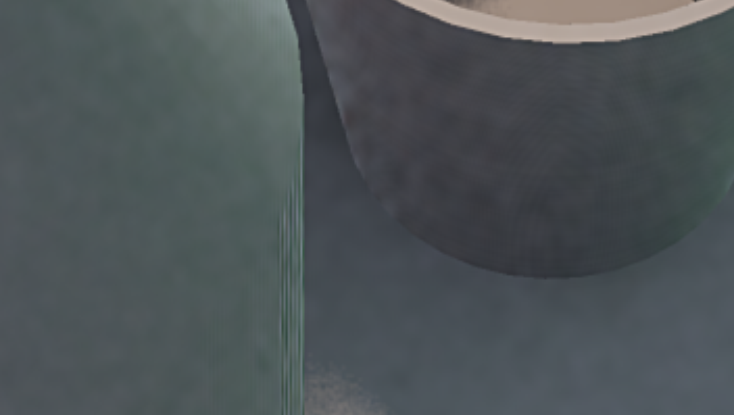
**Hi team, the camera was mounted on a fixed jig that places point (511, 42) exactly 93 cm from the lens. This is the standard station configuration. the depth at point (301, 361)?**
about 76 cm

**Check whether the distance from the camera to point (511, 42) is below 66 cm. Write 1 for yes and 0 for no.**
0

